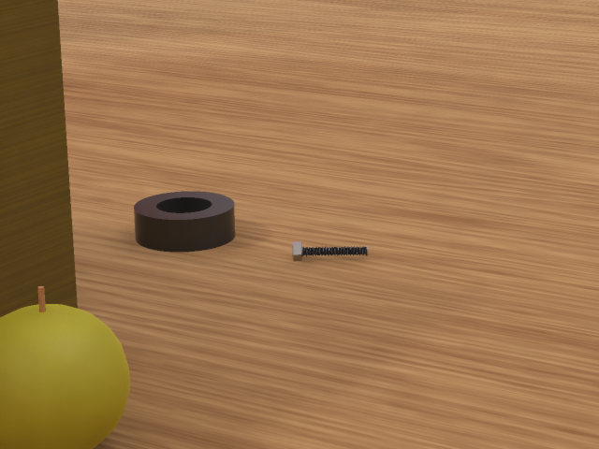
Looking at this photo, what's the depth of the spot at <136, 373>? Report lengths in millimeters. It's about 710mm away.
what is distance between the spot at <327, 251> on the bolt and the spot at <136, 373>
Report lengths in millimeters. Roughly 180mm.
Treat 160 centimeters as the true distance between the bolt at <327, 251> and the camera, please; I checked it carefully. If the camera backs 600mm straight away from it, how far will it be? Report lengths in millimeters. It works out to 2200mm.
